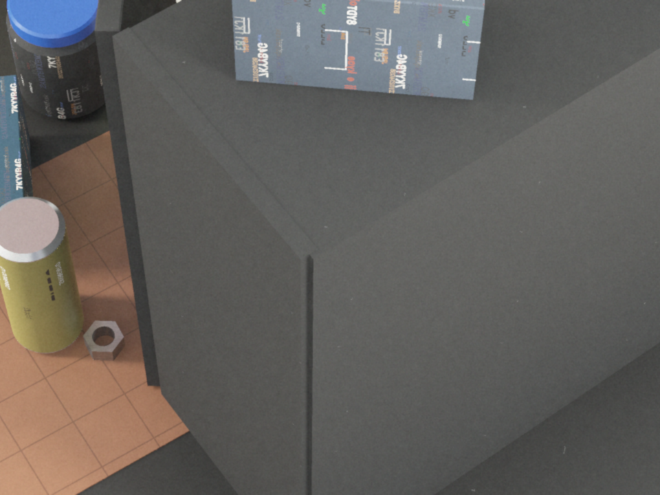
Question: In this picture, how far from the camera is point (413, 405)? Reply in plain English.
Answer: Point (413, 405) sits about 117 cm away.

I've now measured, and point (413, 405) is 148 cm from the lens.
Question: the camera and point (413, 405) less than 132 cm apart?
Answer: no

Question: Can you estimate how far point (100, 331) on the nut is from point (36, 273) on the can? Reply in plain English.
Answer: 14 cm

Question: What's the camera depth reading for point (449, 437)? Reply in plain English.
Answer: 158 cm.

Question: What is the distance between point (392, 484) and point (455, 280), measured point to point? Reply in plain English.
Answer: It comes to 29 cm.

